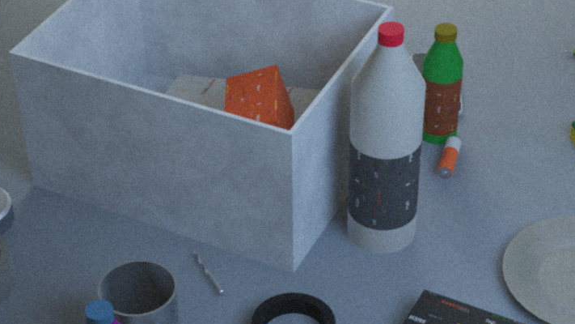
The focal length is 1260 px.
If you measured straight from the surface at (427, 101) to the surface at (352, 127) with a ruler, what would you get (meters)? Roughly 0.25 m.
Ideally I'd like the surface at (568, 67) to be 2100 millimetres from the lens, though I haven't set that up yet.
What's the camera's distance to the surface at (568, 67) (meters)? It's 1.93 m away.
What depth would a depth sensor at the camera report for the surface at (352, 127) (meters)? It's roughly 1.53 m from the lens.
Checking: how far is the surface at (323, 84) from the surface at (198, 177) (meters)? About 0.3 m apart.
